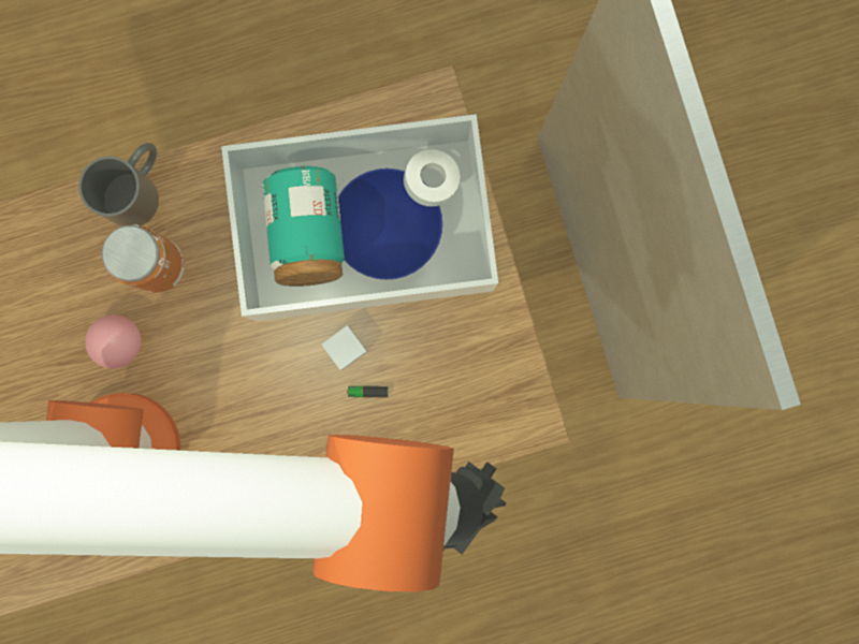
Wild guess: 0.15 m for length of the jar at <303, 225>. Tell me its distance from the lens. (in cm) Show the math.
Actual size ≈ 14.0 cm
Edges: (297, 166), (309, 284)
Size in pixels = √((309 − 297)² + (284 − 166)²) = 119 px
Focal length ≈ 1180 px
Distance = focal length × actual size ÷ size in pixels = 1180 × 14.0 ÷ 119 = 138.8 cm
